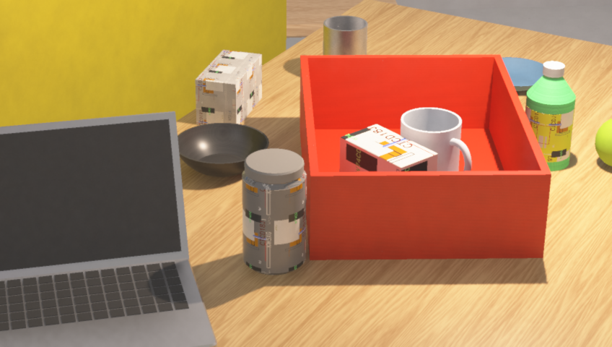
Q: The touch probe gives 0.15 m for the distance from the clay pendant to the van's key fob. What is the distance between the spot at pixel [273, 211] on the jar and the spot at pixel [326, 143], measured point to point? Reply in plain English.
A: Taking depth into account, the spot at pixel [273, 211] on the jar and the spot at pixel [326, 143] are 0.4 m apart.
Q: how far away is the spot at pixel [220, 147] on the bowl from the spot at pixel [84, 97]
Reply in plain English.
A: The spot at pixel [220, 147] on the bowl and the spot at pixel [84, 97] are 0.31 m apart.
